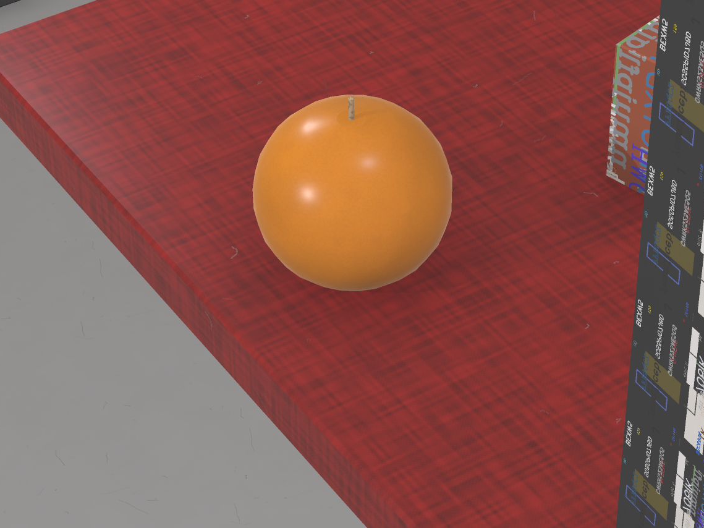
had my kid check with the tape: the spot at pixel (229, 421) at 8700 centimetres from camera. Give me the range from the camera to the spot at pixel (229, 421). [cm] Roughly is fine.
I think there's been a mix-up: it looks like 226 centimetres, not 8700 centimetres.
